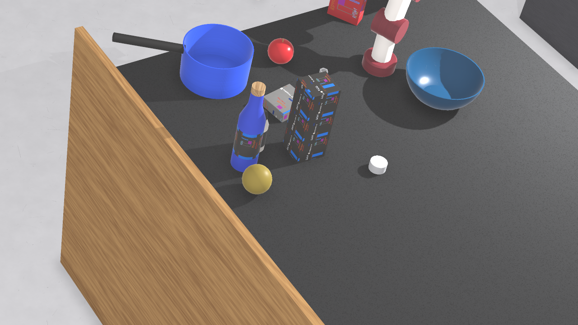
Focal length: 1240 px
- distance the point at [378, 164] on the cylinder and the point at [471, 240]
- 0.28 m
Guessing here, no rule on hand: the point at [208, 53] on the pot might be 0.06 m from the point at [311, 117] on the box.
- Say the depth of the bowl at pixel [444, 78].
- 3.12 m
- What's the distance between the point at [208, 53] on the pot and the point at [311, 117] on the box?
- 0.43 m
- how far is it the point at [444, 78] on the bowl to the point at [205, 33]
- 0.61 m
